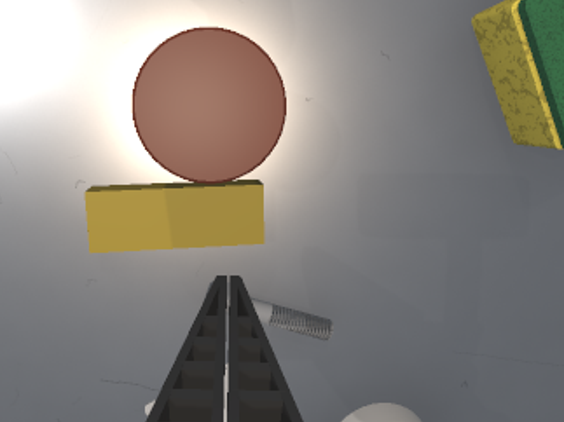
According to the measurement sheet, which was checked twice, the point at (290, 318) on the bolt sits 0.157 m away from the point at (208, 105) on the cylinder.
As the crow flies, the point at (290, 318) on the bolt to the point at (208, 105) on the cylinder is 0.157 m.
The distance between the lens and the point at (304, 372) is 0.292 m.
